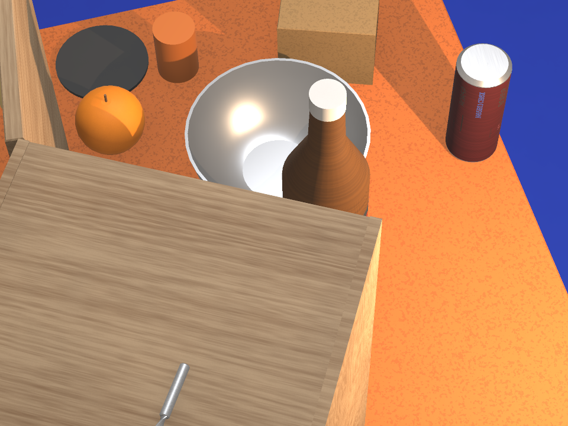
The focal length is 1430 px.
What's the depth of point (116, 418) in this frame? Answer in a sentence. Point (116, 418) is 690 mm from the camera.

In camera coordinates, point (116, 418) has a depth of 690 mm.

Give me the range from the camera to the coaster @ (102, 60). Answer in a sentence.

The camera is separated from the coaster @ (102, 60) by 1172 mm.

